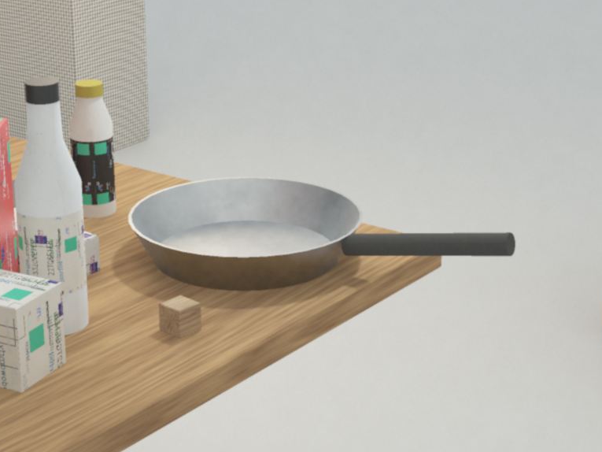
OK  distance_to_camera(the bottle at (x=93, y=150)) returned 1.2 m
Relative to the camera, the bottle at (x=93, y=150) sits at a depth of 1.2 m.
